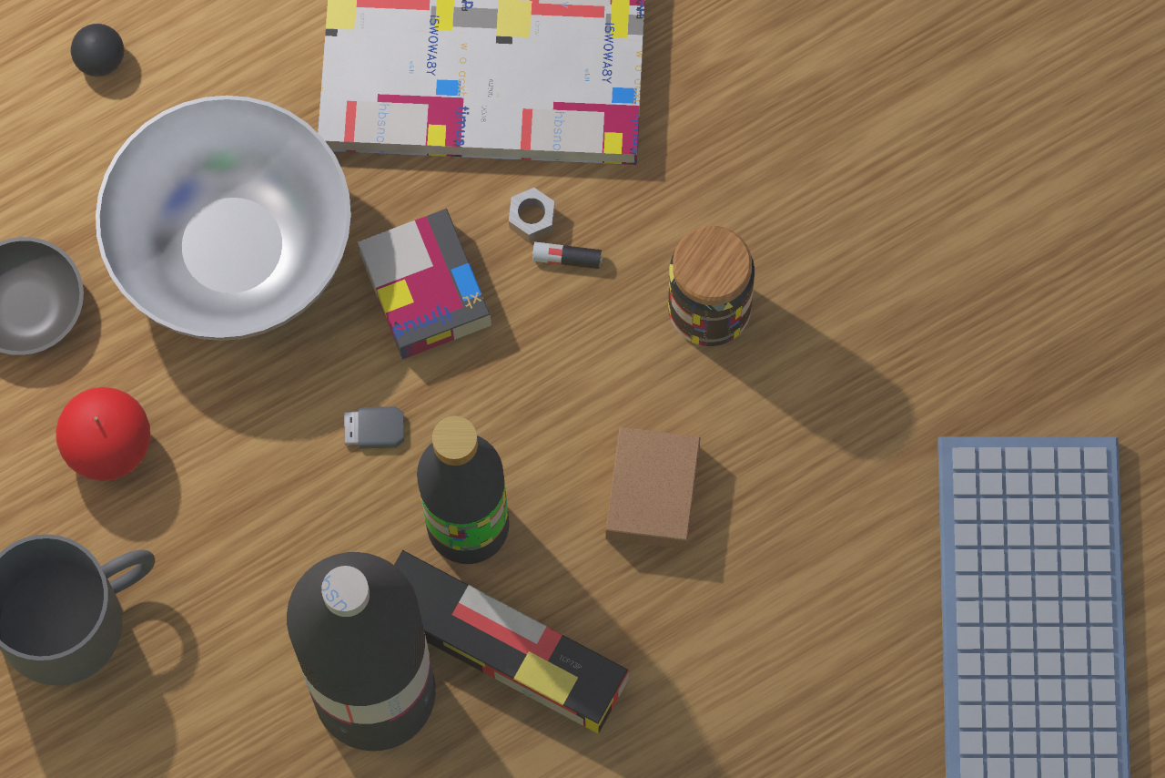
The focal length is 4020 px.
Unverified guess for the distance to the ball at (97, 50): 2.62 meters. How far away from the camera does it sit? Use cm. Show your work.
Physical size ≈ 3.9 cm
Edge pixels: (71, 50), (124, 50)
Size in the image = 124 - 71 = 53 px
Distance from the camera = focal length · physical size / size in the image = 4020 · 3.9 / 53 = 295.8 cm
